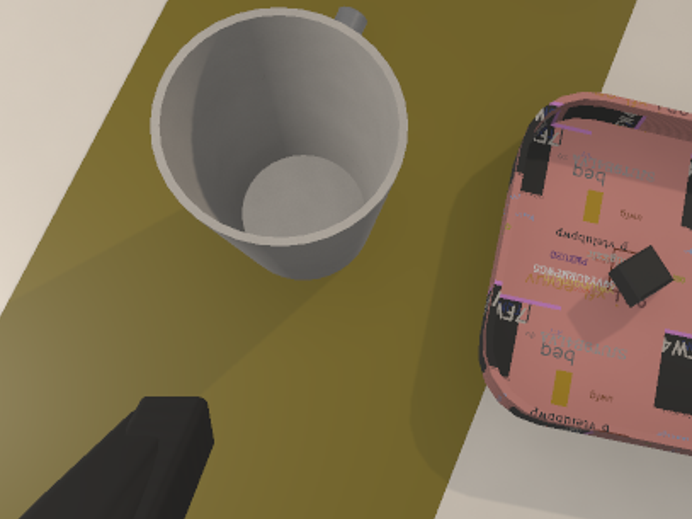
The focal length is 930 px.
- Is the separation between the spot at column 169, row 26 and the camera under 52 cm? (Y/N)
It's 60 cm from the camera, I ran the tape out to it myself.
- N
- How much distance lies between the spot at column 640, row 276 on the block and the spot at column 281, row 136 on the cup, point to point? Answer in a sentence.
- It comes to 22.2 cm.
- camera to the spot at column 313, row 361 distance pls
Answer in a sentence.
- It's 54.7 cm away.
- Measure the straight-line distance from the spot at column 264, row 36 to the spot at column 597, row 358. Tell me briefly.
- 26 cm
